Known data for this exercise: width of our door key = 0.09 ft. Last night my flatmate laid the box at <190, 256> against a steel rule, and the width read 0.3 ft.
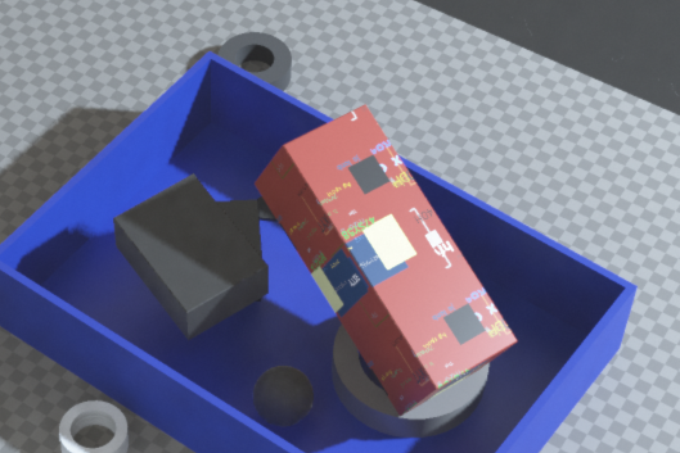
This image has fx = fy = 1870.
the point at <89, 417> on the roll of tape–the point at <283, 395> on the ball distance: 0.4 ft
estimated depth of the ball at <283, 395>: 3.8 ft
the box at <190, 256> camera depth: 3.9 ft
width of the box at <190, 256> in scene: 0.3 ft
